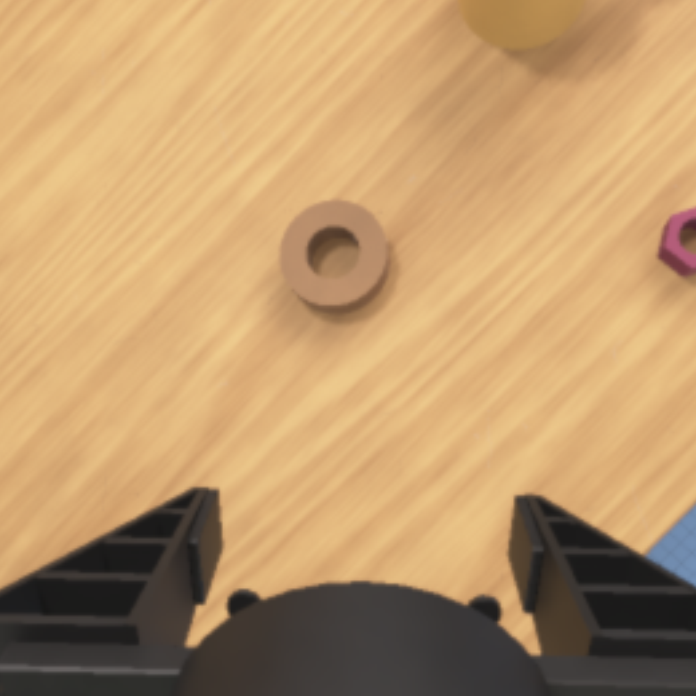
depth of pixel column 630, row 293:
414 mm
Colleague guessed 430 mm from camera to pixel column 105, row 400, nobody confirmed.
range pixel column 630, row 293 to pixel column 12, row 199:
395 mm
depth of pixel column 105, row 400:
450 mm
